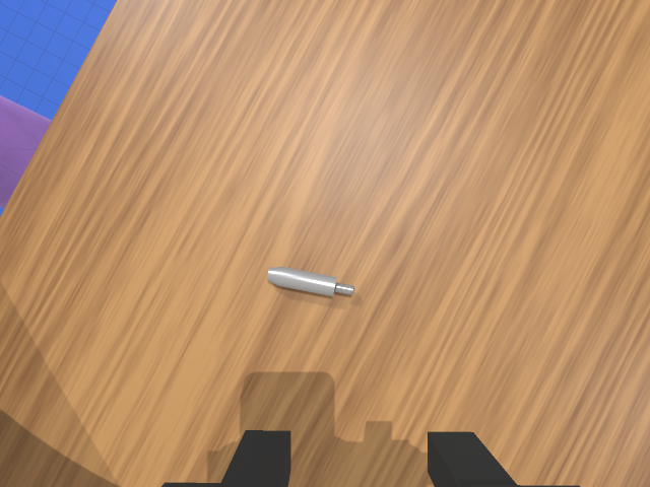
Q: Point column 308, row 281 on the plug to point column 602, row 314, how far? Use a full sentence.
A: As the crow flies, point column 308, row 281 on the plug to point column 602, row 314 is 168 millimeters.
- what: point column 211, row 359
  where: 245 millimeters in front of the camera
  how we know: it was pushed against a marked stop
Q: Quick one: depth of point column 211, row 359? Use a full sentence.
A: The depth at point column 211, row 359 is 245 millimeters.
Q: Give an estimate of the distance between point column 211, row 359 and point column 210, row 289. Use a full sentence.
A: As the crow flies, point column 211, row 359 to point column 210, row 289 is 40 millimeters.
